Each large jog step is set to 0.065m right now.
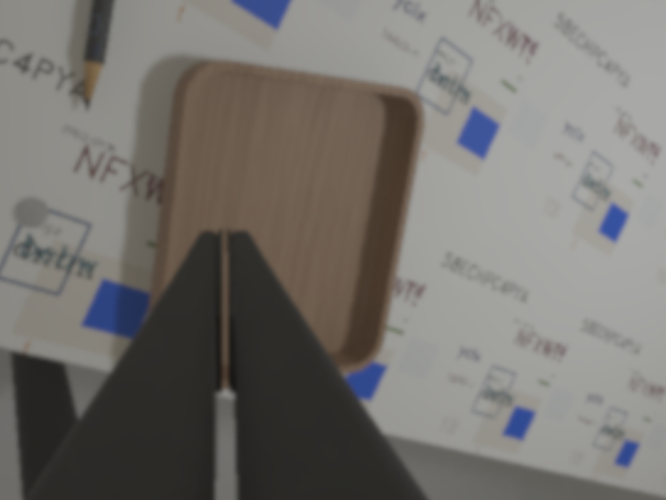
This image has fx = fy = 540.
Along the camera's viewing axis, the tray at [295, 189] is 0.42m out.
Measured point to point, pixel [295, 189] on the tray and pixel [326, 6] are 0.14m apart.
